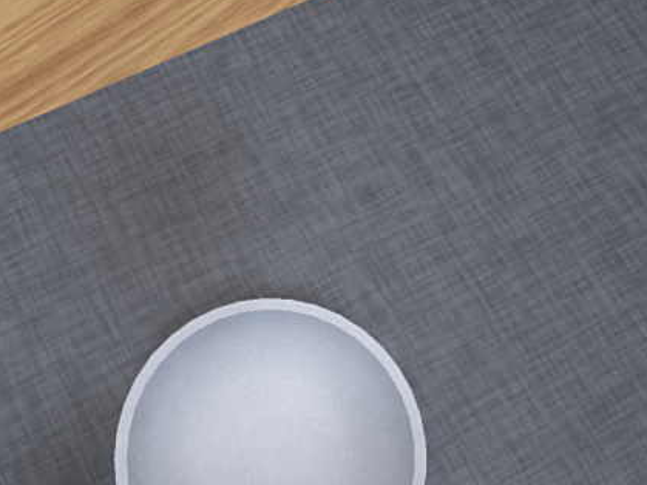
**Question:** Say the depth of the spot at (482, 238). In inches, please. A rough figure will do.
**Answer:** around 8 inches

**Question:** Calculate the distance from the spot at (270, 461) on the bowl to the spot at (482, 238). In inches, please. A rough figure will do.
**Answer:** around 4 inches

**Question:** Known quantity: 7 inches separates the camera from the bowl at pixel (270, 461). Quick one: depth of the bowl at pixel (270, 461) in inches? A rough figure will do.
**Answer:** 7 inches

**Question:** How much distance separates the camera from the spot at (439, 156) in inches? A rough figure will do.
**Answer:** around 9 inches

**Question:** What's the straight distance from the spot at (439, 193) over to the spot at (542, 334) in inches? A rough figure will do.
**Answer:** around 2 inches

